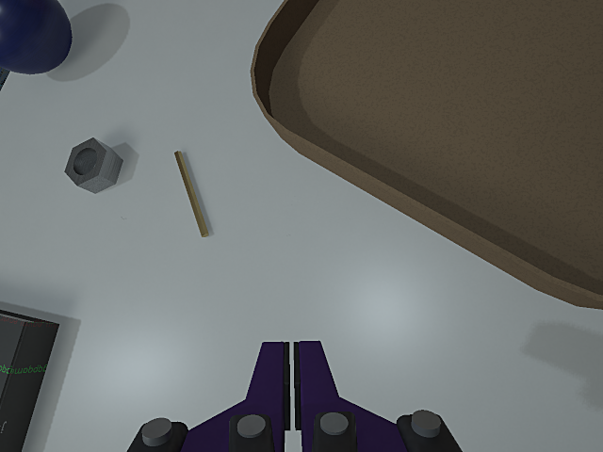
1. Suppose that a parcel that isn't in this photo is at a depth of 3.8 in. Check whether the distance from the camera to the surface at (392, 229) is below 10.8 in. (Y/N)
Y
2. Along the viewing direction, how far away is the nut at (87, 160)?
About 9.4 in
